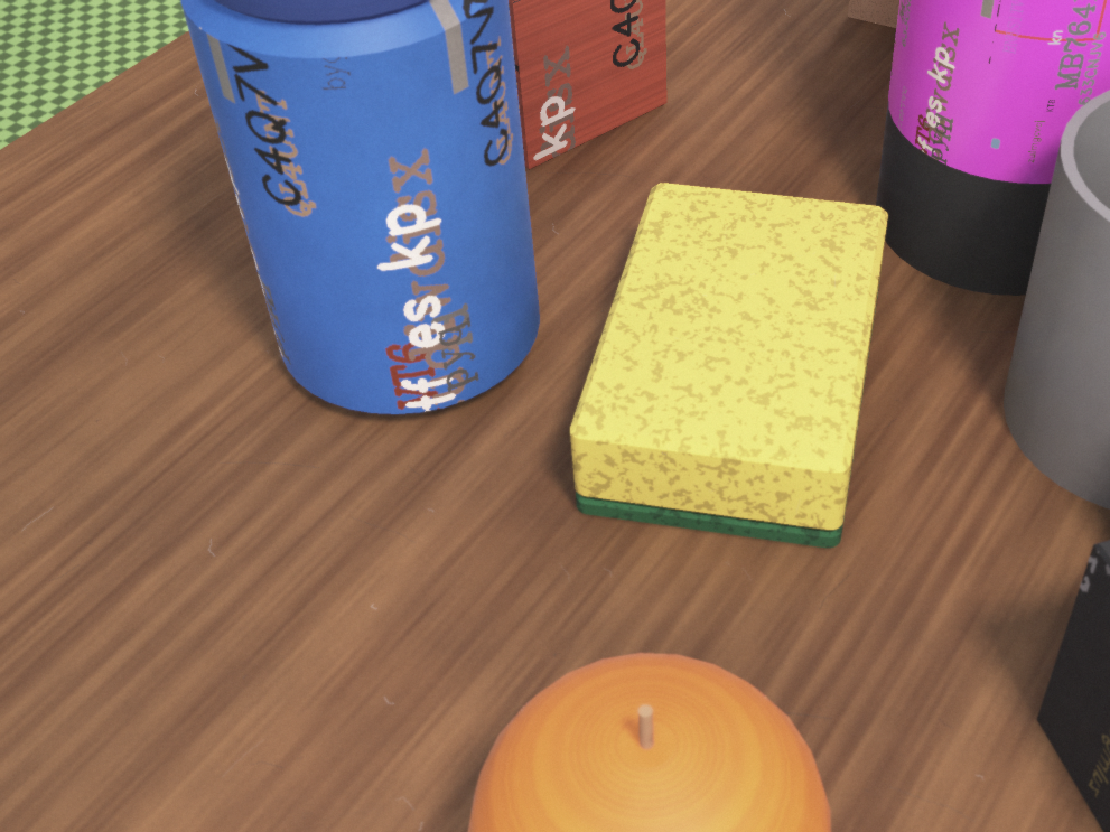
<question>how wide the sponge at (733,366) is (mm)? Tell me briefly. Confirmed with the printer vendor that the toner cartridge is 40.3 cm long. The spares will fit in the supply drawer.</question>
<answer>roughly 68 millimetres</answer>
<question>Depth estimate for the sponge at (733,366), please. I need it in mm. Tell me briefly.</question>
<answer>Looks like 362 millimetres.</answer>
